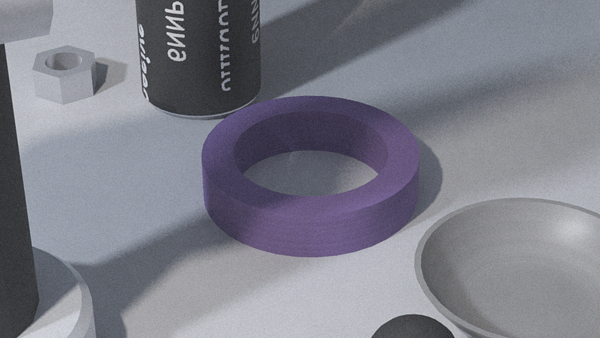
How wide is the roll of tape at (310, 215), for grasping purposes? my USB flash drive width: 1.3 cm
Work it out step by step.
Depth: about 67.1 cm
Opposite edges: (202, 173), (418, 179)
Apparent size = sqrt((418 - 202)^2 + (179 - 173)^2) = 216 px
Focal length: about 1400 px
Real size = depth * apparent size / focal length = 67.1 * 216 / 1400 = 10.4 cm
